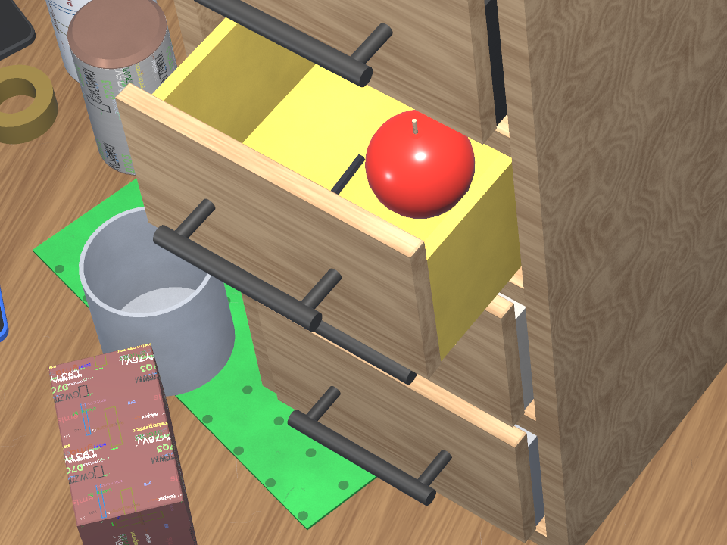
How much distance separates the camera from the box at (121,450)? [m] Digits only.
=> 1.74
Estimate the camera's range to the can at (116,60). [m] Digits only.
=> 1.86
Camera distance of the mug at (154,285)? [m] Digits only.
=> 1.89
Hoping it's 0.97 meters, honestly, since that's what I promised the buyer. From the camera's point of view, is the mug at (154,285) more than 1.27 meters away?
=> yep
